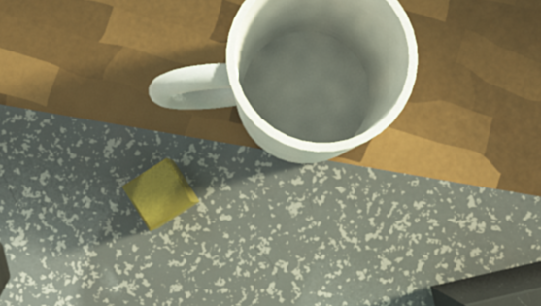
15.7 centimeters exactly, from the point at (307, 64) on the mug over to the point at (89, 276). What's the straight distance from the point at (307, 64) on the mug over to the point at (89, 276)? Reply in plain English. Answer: The stated value is 15.7 centimeters.
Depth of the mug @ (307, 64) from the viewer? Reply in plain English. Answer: That's 32.5 centimeters.
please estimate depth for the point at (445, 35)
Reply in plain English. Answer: Depth: 33.3 centimeters.
